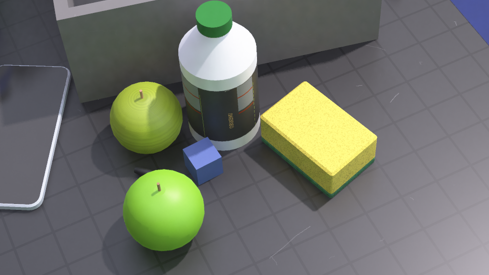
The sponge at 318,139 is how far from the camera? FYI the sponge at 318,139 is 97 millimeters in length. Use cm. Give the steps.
True span = 9.7 cm (given)
Edge pixels: (276, 102), (360, 173)
Span in pixels = sqrt((360 - 276)**2 + (173 - 102)**2) = 110 px
Focal length ~ 1000 px
Depth = focal length * true span / span in pixels = 1000 * 9.7 / 110 = 88.2 cm
